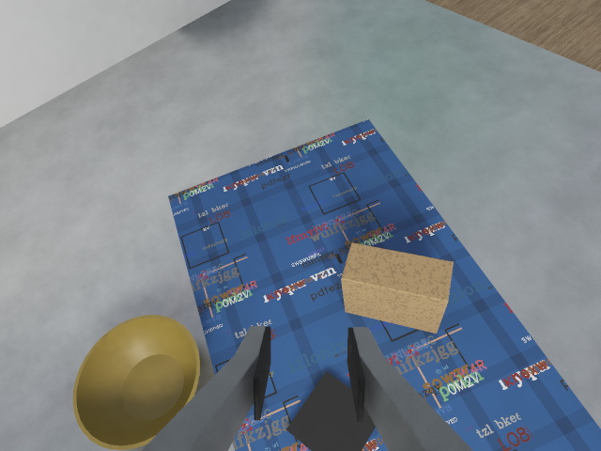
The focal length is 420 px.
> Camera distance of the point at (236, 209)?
47.6 cm
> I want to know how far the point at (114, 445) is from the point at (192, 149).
34.4 cm
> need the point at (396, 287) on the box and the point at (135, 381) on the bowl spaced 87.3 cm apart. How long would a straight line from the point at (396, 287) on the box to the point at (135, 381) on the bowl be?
24.6 cm
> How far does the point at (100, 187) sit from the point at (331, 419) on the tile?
38.9 cm
